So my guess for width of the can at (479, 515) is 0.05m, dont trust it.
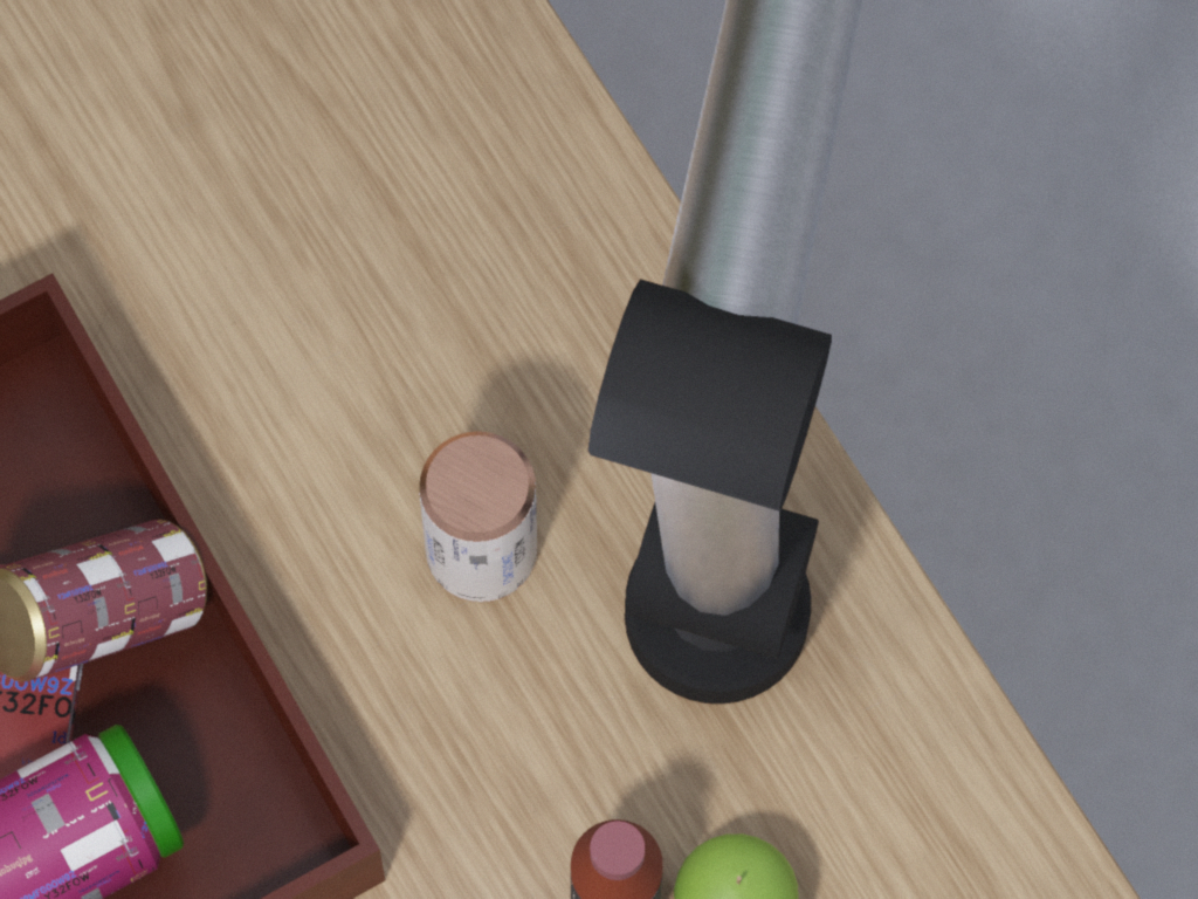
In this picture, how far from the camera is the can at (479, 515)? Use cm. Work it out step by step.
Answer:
Real size ≈ 6.4 cm
Endpoints: (422, 518), (536, 514)
Apparent size = √((536 - 422)² + (518 - 514)²) = 114 px
Focal length ≈ 4090 px
Depth = focal length × real size / apparent size = 4090 × 6.4 / 114 = 229.6 cm
